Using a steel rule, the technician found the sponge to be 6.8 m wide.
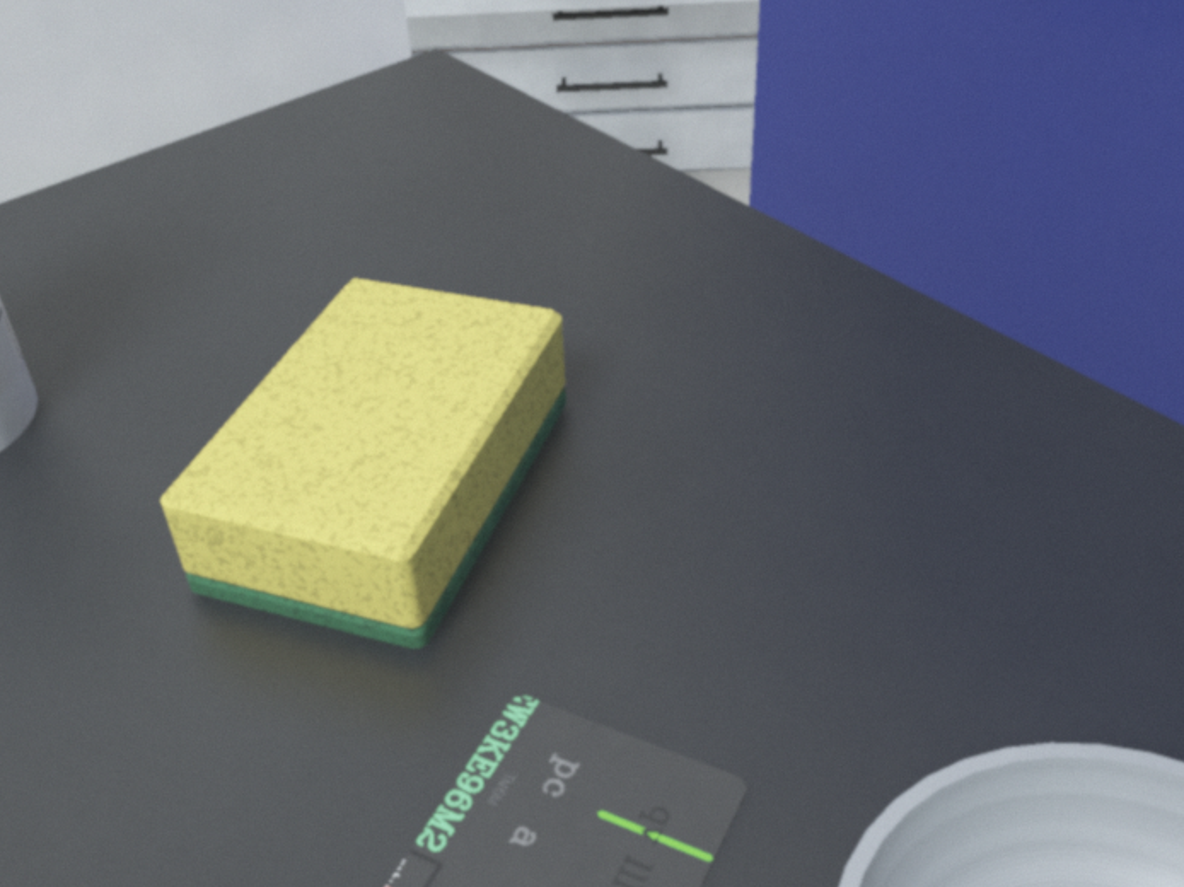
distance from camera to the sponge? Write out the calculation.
6.8 m can't be right, so I'll go by the picture.
Physical span ≈ 6.8 cm
Edges: (260, 385), (497, 522)
Apparent span = √((497 − 260)² + (522 − 385)²) = 274 px
Focal length ≈ 1290 px
Depth = focal length × physical span / apparent span = 1290 × 6.8 / 274 = 32.0 cm
